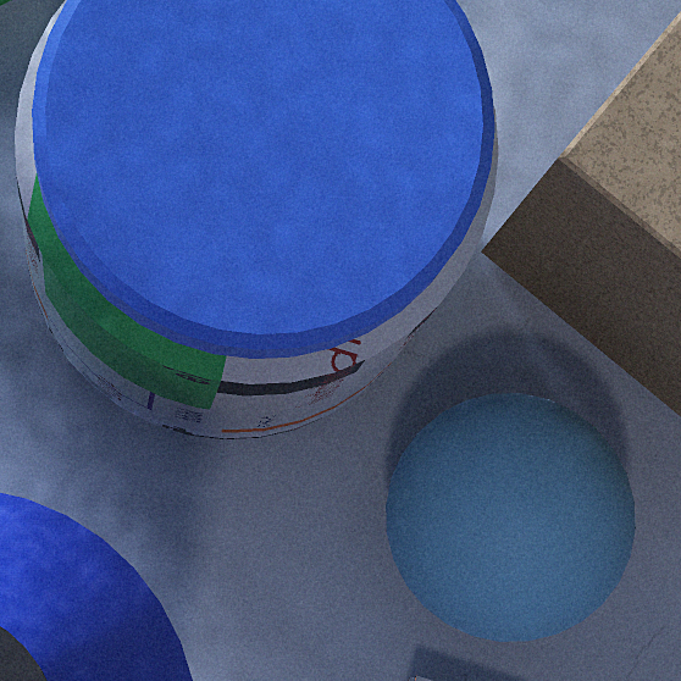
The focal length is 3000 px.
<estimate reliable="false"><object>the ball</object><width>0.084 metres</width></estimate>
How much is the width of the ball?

0.042 metres.

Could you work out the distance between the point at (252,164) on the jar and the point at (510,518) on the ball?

0.096 metres.

